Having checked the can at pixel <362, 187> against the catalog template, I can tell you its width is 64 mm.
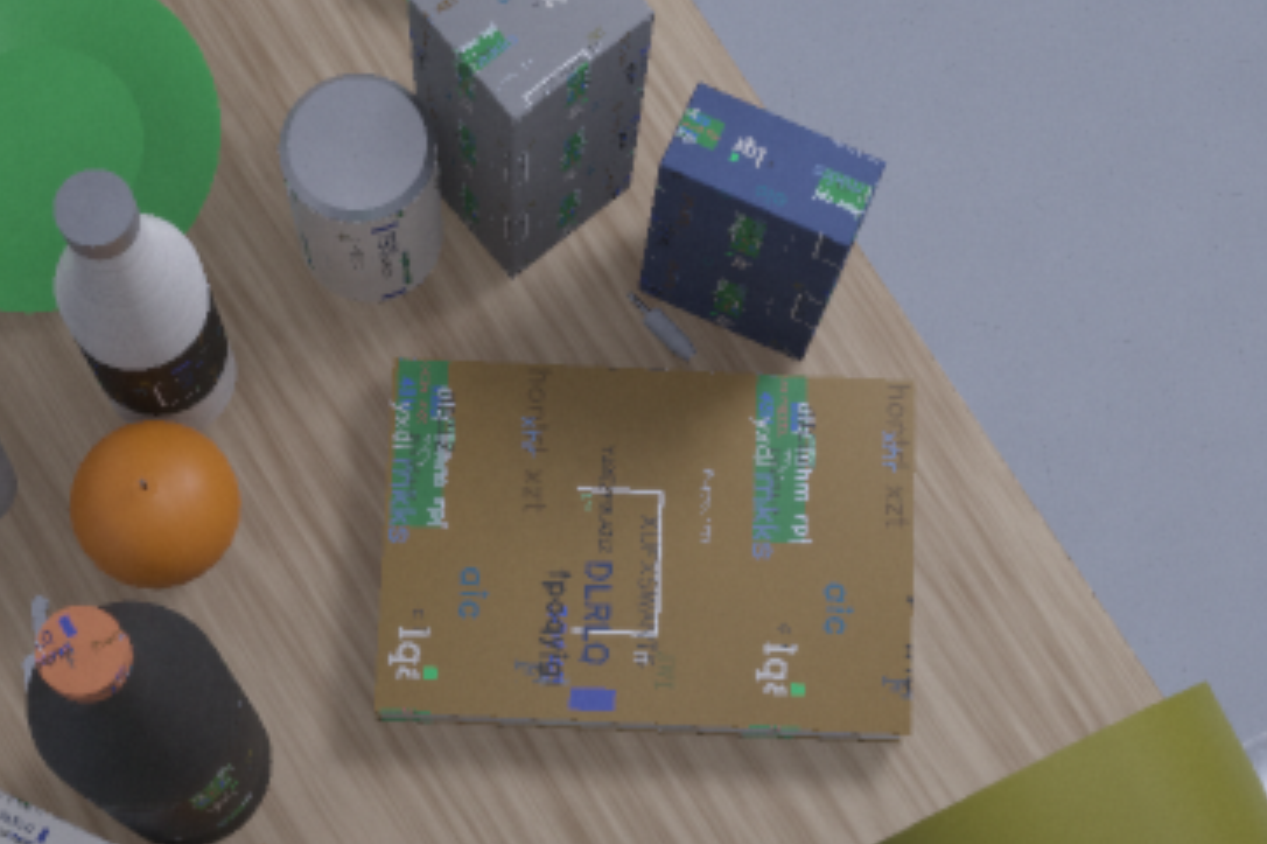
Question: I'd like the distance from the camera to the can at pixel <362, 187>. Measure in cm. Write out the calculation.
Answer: Real size = 6.4 cm (as stated)
Edge pixels: (287, 194), (440, 182)
Apparent size = sqrt((440 - 287)^2 + (194 - 182)^2) = 153 px
Focal length ≈ 2650 px
Distance = focal length * real size / apparent size = 2650 * 6.4 / 153 = 110.8 cm
